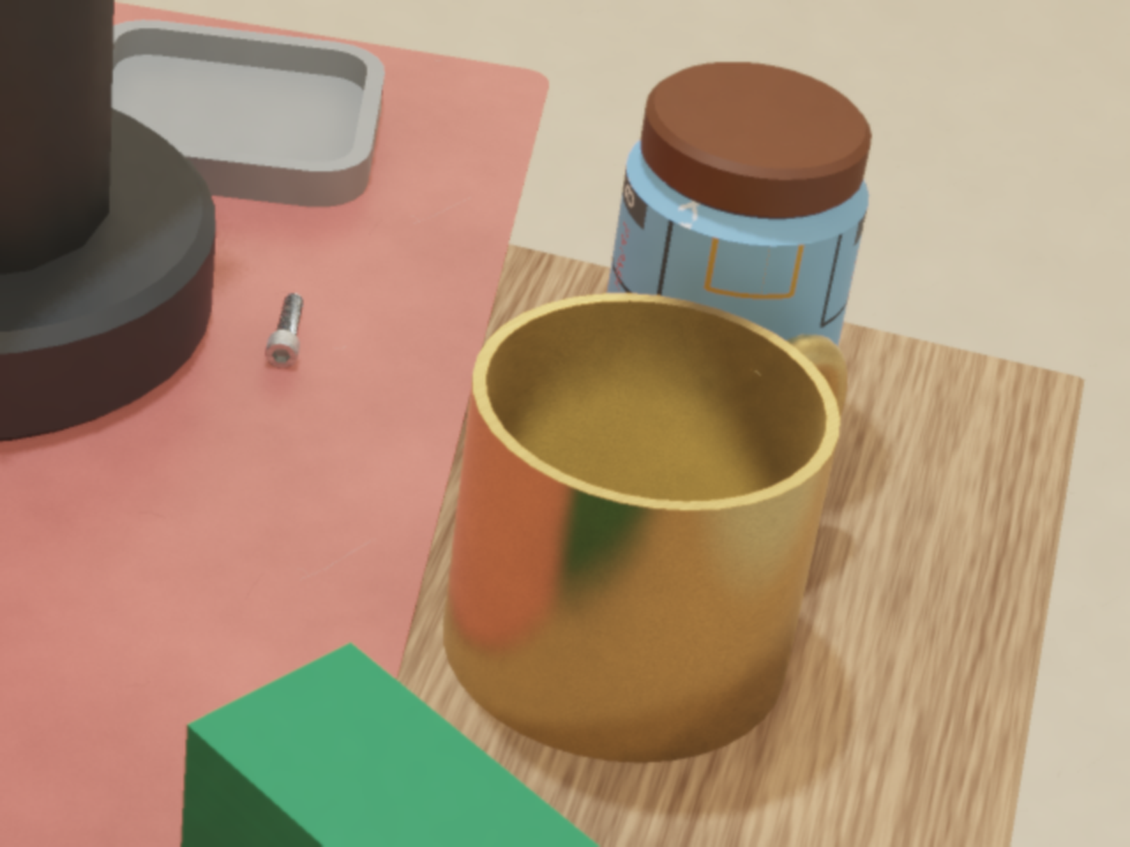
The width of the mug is 8 cm.
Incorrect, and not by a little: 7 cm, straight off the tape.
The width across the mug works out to 7 cm.
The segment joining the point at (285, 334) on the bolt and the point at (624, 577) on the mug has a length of 15 cm.
